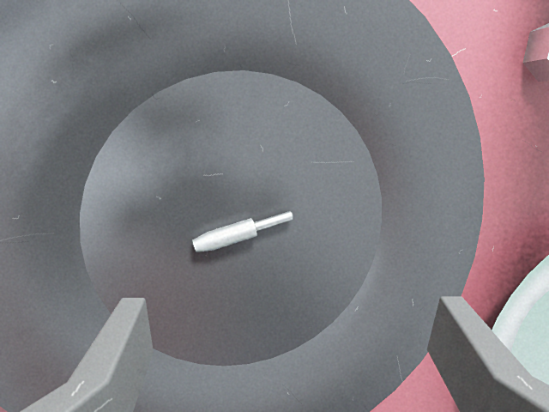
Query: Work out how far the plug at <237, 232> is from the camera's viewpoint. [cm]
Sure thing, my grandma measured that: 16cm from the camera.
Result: 16 centimeters
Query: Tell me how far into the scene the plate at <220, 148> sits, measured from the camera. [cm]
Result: 15.9 centimeters
